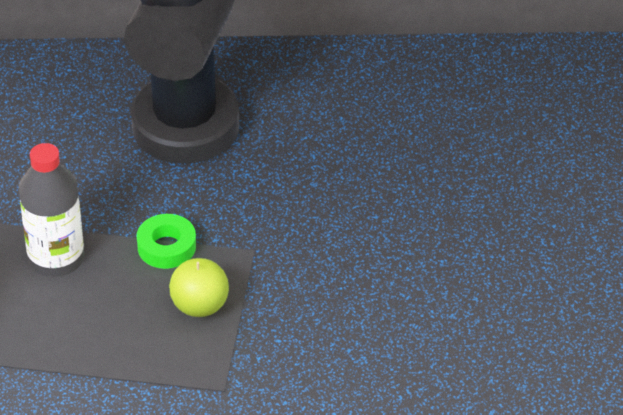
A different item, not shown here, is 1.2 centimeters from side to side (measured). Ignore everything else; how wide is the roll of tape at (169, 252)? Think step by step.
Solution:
Distance ≈ 255.4 cm
Endpoints: (138, 241), (195, 241)
Size in the image = 195 - 138 = 57 px
Focal length ≈ 2330 px
True size = distance × size in the image / focal length = 255.4 × 57 / 2330 = 6.2 cm
